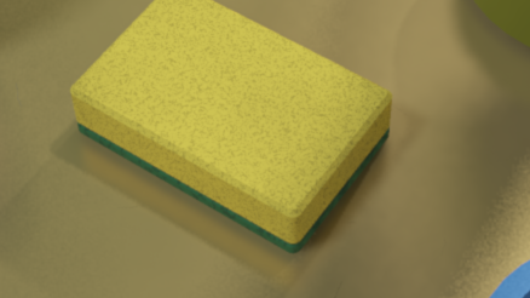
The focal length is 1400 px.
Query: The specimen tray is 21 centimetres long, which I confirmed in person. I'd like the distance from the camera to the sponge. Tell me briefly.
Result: The camera is 52.5 centimetres from the sponge.
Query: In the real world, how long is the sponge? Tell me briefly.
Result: around 10.8 centimetres
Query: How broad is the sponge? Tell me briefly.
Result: Around 7.2 centimetres across.
